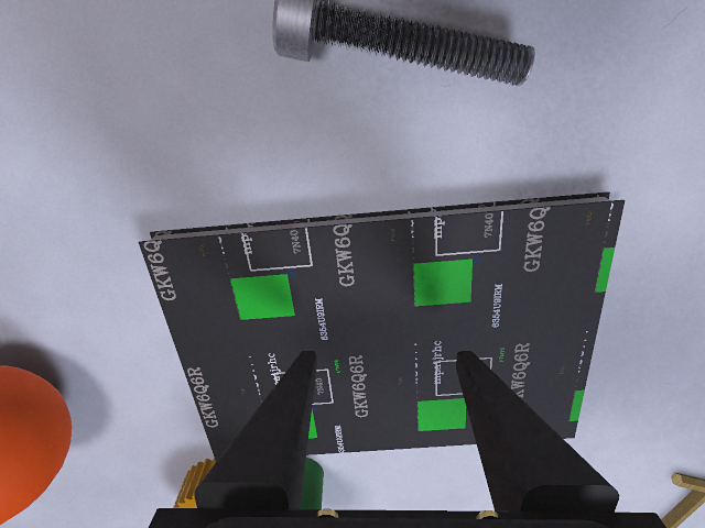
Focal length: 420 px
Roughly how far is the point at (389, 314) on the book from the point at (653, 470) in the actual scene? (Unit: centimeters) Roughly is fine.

19 centimetres or so.

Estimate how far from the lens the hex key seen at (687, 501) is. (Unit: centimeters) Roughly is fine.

I'd say 24 centimetres.

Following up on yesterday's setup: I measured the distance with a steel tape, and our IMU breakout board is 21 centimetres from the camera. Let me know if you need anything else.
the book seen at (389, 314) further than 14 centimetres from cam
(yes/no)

yes

